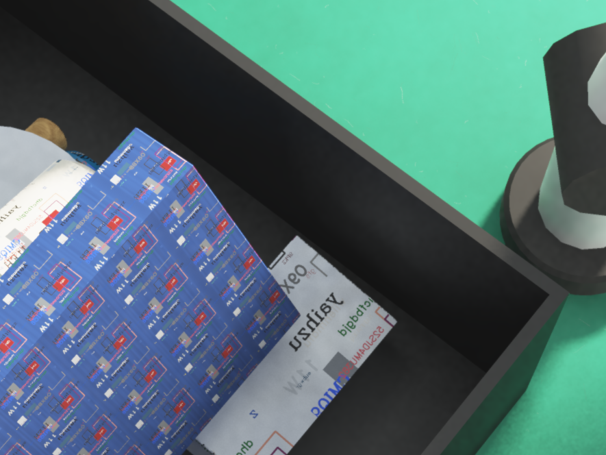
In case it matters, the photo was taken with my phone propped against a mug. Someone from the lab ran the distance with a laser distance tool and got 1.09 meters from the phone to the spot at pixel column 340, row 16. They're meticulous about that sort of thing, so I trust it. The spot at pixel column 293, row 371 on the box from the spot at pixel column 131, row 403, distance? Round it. It comes to 0.12 meters.
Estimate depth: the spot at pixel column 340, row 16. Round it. You said it's 1.09 meters.
